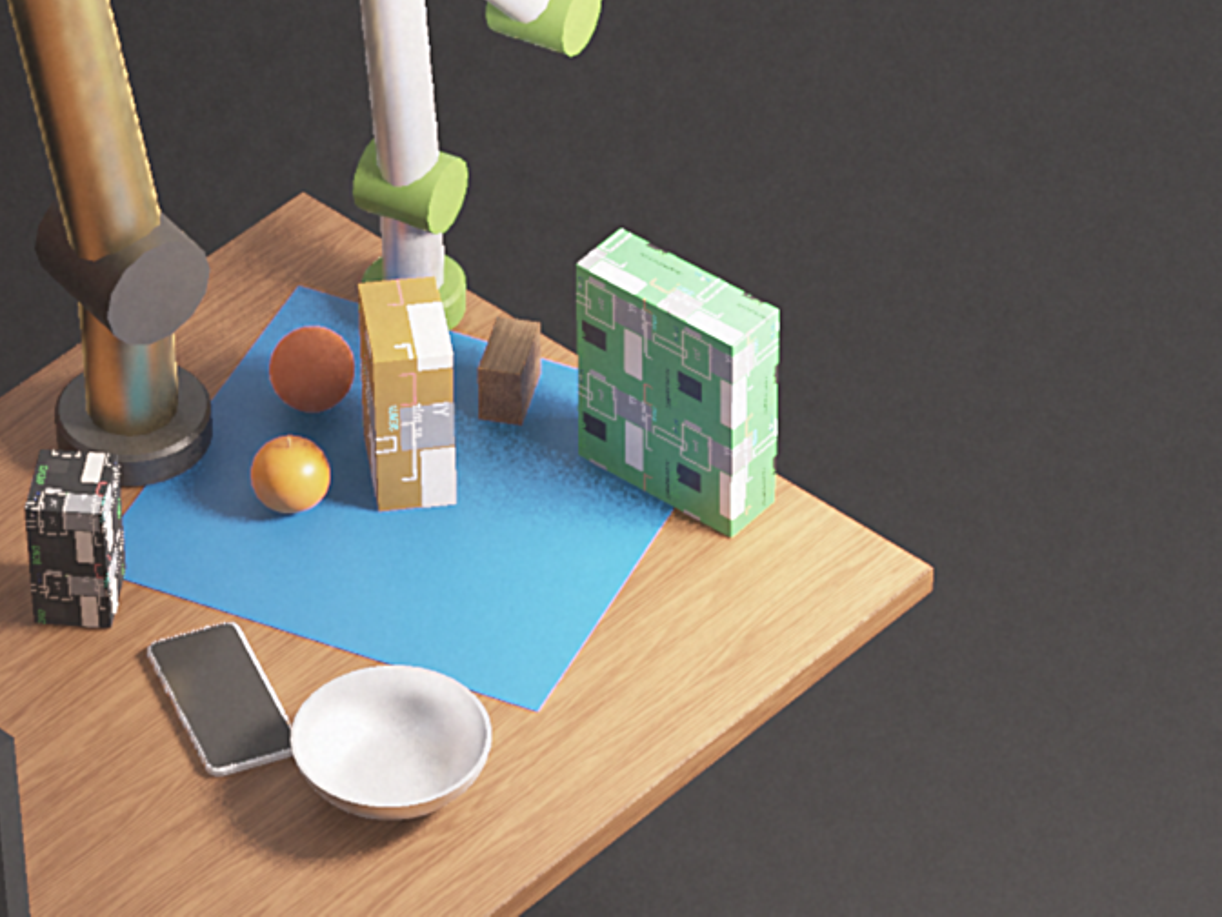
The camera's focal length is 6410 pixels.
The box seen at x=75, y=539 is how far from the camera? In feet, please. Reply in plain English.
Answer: It's about 16.8 feet away.
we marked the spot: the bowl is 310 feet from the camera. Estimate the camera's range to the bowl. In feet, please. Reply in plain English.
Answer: Roughly 16.7 feet. The 310 feet figure must have the wrong number or unit.
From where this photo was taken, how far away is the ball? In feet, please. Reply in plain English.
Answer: It's 17.5 feet away.
